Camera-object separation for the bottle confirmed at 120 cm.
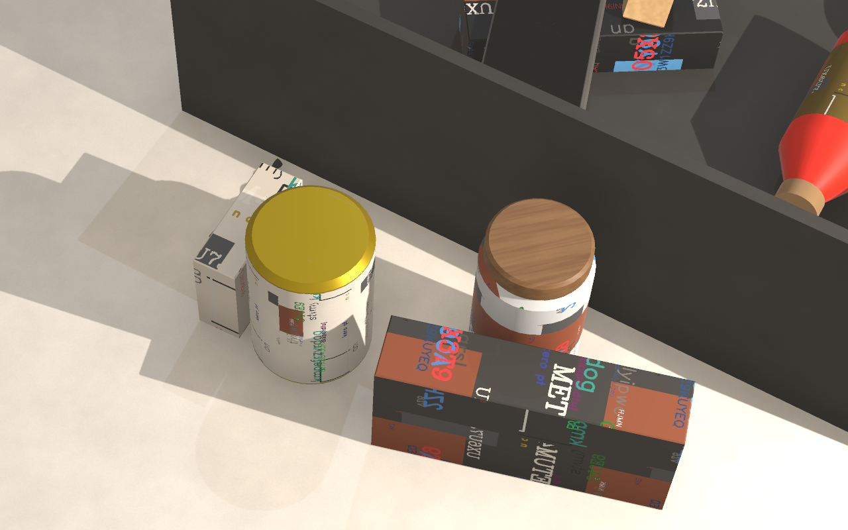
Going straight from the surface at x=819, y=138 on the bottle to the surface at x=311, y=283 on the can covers 36.7 cm.
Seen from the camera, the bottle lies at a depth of 120 cm.
